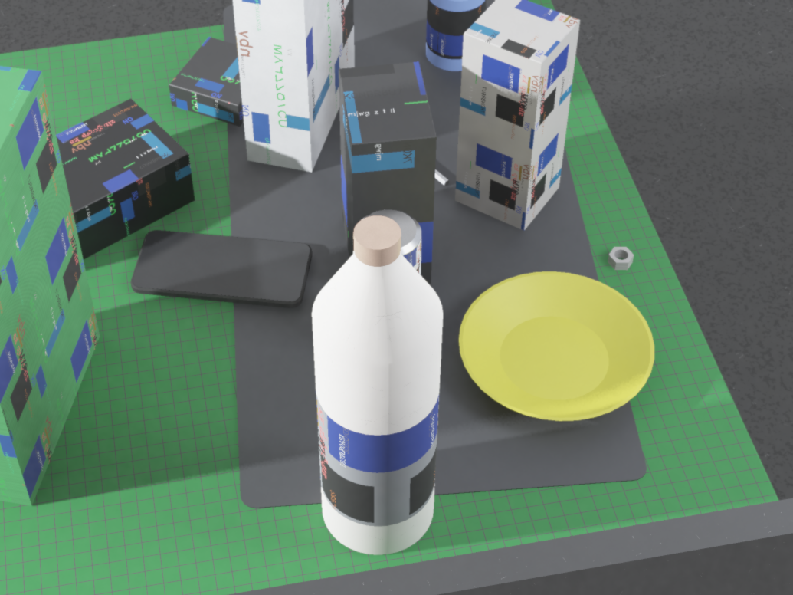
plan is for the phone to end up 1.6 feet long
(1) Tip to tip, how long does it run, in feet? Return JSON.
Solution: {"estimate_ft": 0.5}
